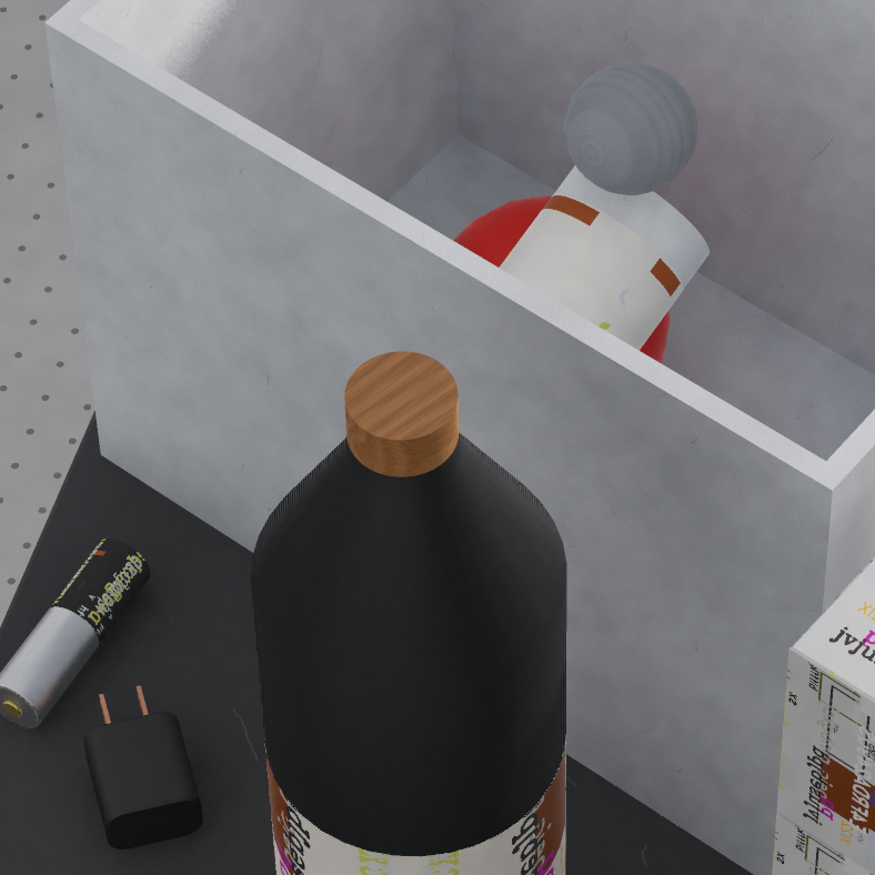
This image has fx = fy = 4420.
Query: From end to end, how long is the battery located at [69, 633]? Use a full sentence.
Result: Along its longest axis, the battery located at [69, 633] measures 0.074 meters.
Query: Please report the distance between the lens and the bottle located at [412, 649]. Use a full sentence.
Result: Measured from the camera, the bottle located at [412, 649] is 1.193 meters away.
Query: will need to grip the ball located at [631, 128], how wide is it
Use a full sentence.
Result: The width of the ball located at [631, 128] is 0.041 meters.
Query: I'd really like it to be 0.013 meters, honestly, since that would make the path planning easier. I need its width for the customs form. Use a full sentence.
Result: The width across the ball located at [631, 128] works out to 0.041 meters.
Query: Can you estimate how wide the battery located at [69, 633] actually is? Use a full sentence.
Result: Measured across, the battery located at [69, 633] comes to 0.021 meters.
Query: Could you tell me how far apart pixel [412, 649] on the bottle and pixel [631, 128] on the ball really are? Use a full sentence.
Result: A straight line from pixel [412, 649] on the bottle to pixel [631, 128] on the ball would be 0.269 meters long.
